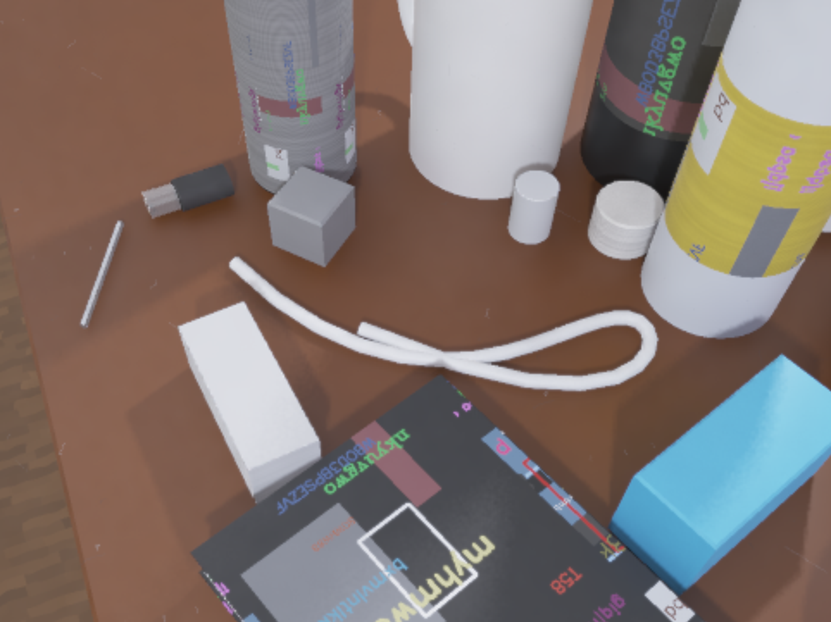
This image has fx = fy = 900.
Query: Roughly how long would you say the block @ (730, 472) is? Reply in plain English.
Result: The longest visible dimension of the block @ (730, 472) is 8.9 cm.
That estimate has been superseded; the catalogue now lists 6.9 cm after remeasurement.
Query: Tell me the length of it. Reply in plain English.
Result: The true length of the block @ (730, 472), not its pixel size, is 6.9 cm.
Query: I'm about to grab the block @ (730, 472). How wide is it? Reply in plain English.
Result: The block @ (730, 472) measures 2.8 cm across.
